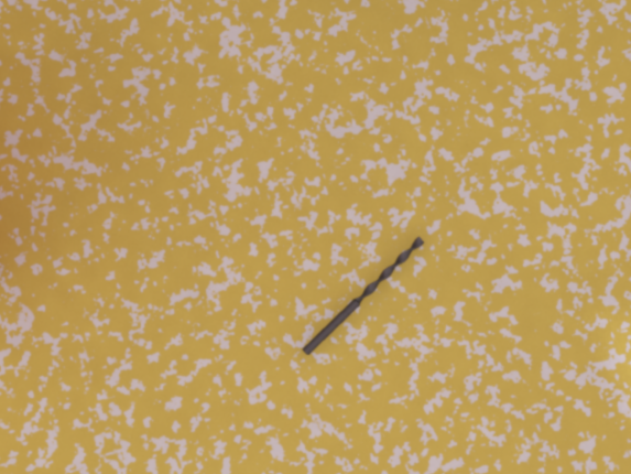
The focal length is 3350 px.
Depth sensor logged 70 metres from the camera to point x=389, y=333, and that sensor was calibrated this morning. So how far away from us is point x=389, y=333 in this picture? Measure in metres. I think there's been a mix-up: it looks like 1.107 metres, not 70 metres.
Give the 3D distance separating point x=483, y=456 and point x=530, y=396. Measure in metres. 0.025 metres
